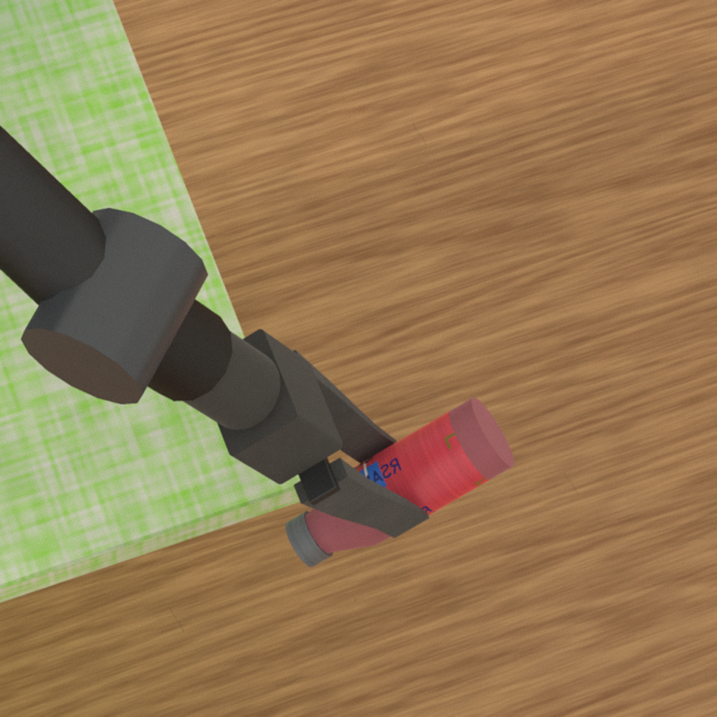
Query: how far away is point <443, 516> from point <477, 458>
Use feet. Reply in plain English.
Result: The distance from point <477, 458> to point <443, 516> is 2.9 ft.
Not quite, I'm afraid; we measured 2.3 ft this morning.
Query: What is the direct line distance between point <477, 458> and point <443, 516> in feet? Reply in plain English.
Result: The vector from point <477, 458> to point <443, 516> has a length of 2.3 ft.
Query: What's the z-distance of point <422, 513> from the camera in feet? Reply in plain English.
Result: Point <422, 513> is at a depth of 3.6 ft.
